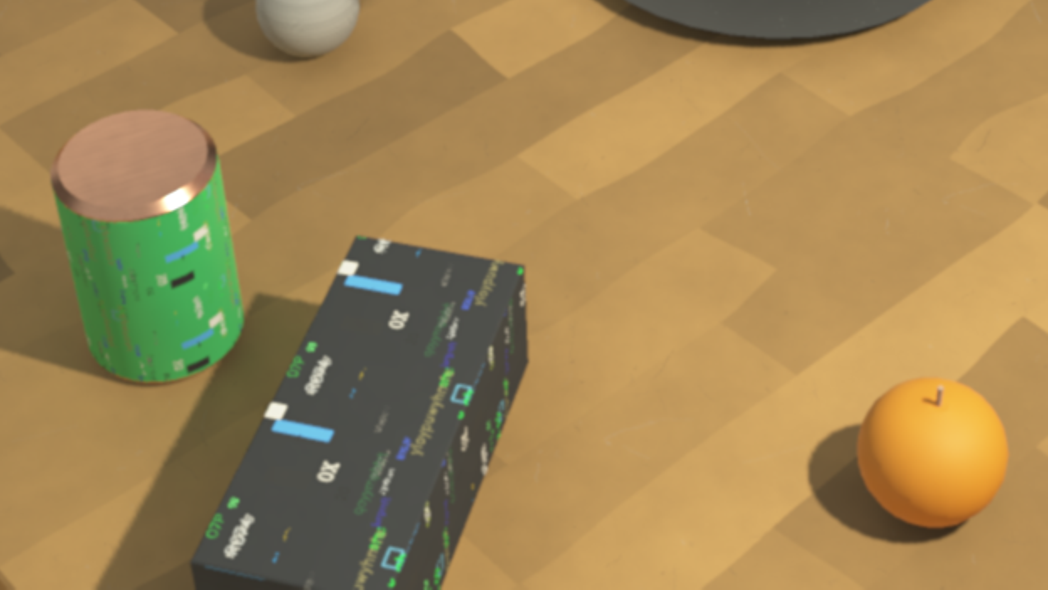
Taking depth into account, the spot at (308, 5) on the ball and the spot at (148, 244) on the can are 24.2 centimeters apart.
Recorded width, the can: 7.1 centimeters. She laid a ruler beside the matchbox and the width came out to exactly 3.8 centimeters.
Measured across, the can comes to 7.1 centimeters.
